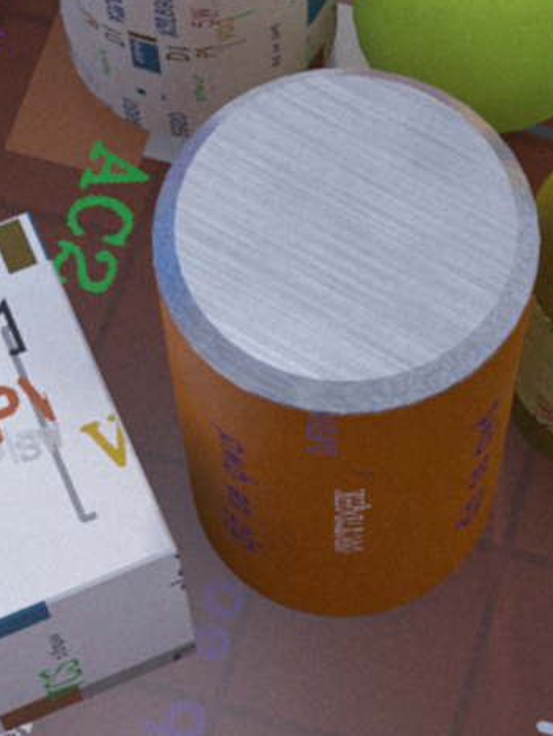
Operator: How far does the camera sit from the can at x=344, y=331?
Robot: The depth is 36.6 centimetres.
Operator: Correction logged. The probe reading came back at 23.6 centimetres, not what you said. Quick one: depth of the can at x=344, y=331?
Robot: I'll go with the given 23.6 centimetres.
